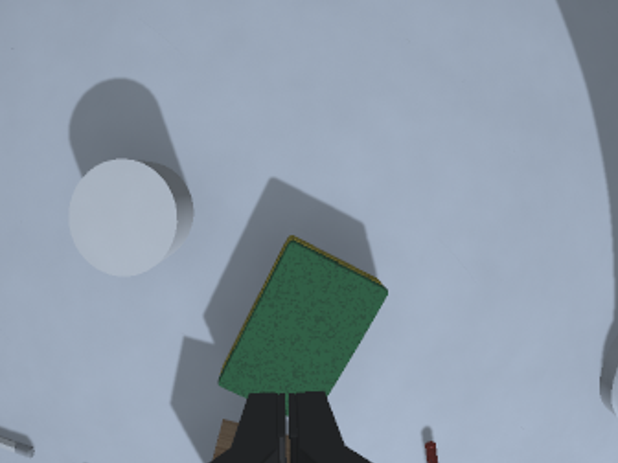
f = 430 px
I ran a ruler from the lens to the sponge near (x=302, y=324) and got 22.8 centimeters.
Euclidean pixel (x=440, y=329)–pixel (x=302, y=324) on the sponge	9.4 centimeters
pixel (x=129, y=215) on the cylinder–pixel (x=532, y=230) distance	24 centimeters
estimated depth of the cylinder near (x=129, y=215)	20.3 centimeters
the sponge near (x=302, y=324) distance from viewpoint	22.8 centimeters
